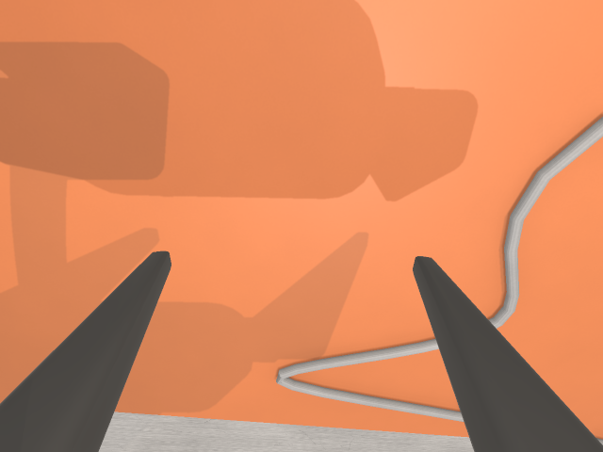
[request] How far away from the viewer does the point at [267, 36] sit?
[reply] 5 inches
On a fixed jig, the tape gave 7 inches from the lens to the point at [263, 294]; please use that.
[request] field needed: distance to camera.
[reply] 7 inches
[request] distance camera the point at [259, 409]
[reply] 9 inches
